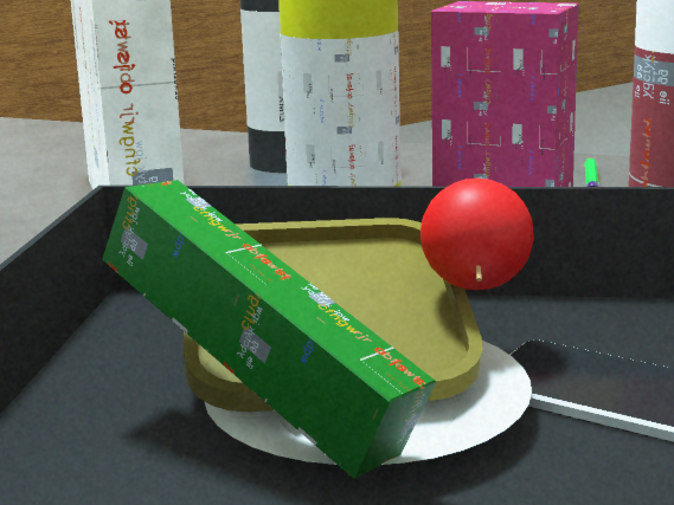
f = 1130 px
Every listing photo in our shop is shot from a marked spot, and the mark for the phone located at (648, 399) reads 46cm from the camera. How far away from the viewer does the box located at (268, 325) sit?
That's 40.6cm.

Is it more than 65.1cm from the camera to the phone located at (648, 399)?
No.

